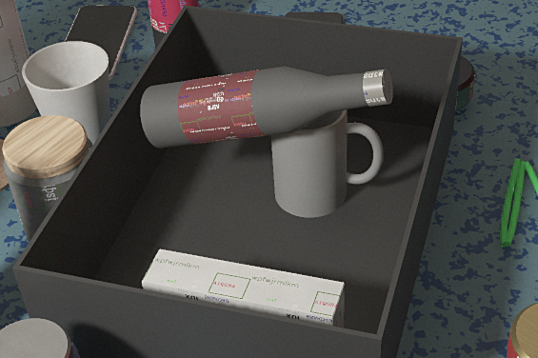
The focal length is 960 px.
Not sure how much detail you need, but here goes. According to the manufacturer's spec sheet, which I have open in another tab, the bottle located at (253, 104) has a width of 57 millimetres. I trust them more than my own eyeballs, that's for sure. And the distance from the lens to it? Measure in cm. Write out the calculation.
Real size ≈ 5.7 cm (from the question)
Edges: (262, 70), (270, 134)
Size in pixels = √((270 - 262)² + (134 - 70)²) = 64 px
Distance from the camera = focal length × real size / size in pixels = 960 × 5.7 / 64 = 85.5 cm
